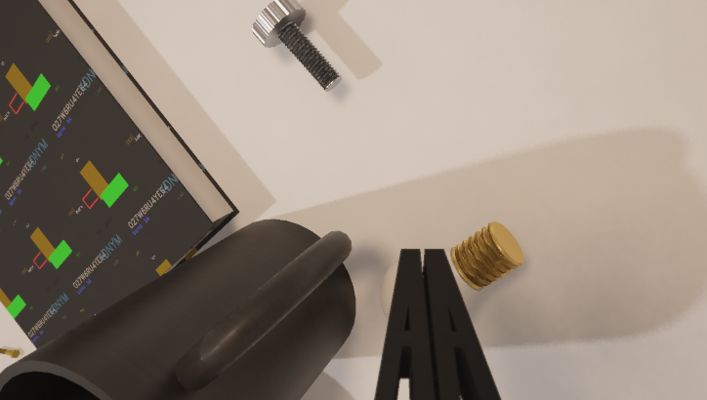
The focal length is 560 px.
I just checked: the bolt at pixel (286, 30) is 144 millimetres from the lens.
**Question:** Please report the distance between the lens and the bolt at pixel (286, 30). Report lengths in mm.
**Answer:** 144 millimetres.

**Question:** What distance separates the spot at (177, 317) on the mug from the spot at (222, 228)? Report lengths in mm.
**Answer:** ~66 millimetres.

